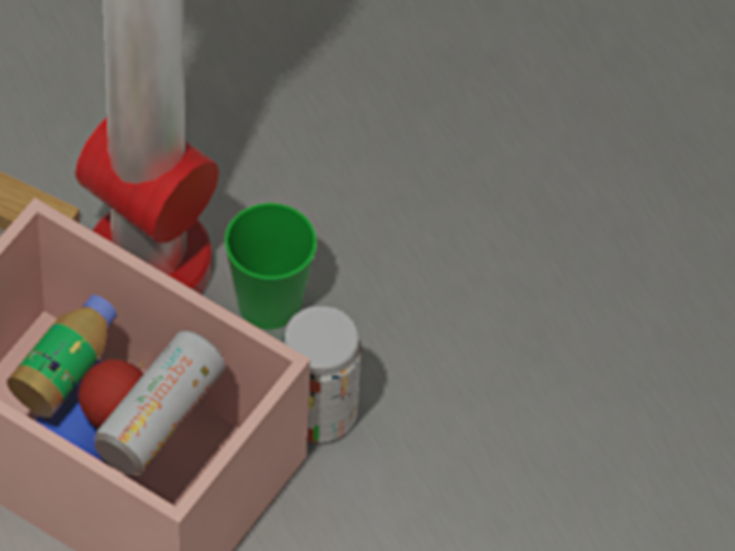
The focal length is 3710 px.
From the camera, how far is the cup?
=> The depth of the cup is 11.4 feet.
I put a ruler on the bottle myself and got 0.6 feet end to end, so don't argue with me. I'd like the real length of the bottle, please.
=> The span of the bottle along its longest direction is 0.6 feet.
